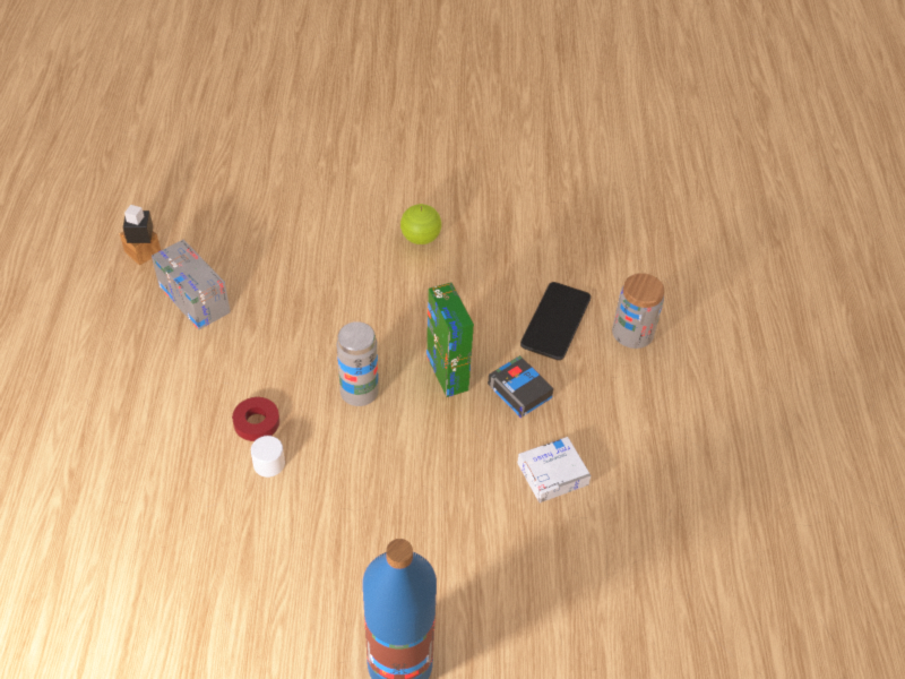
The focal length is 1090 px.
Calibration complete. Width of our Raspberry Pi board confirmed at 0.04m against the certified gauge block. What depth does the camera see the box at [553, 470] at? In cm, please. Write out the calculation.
True size ≈ 9.0 cm
Endpoints: (526, 479), (580, 459)
Size in the image = sqrt((580 - 526)^2 + (479 - 459)^2) = 58 px
Distance = focal length * true size / size in the image = 1090 * 9.0 / 58 = 169.1 cm
